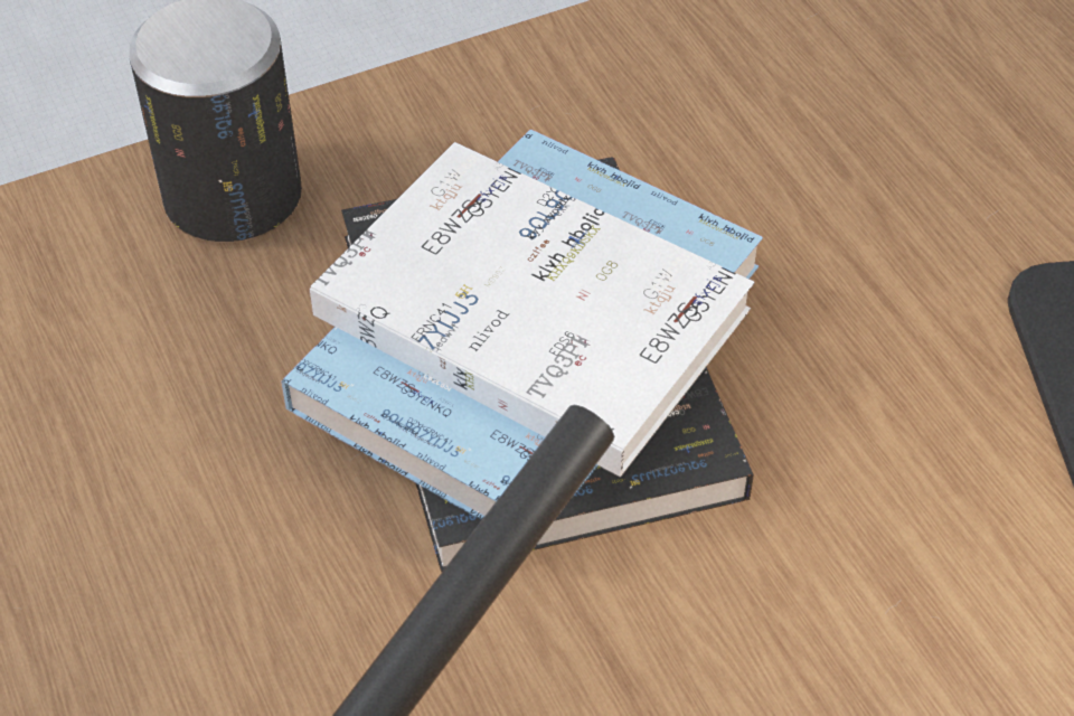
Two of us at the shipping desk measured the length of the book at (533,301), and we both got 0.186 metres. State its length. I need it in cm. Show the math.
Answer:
Real size ≈ 18.6 cm (from the question)
There's nothing to calculate: the length is 18.6 cm.
